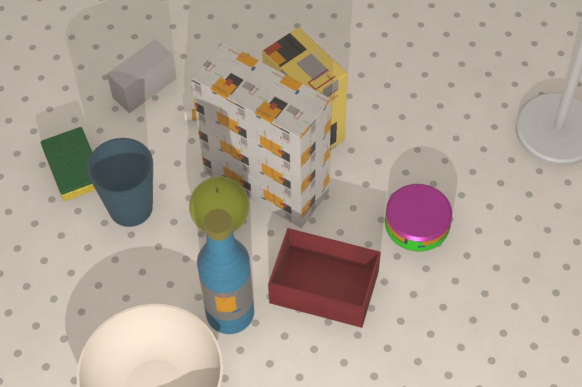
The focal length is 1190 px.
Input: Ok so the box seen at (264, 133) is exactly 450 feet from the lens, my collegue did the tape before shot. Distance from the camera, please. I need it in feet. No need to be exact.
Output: That 450 feet doesn't fit this picture. I'd estimate 5 feet.
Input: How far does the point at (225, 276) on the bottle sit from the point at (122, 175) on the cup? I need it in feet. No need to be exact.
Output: 1 foot
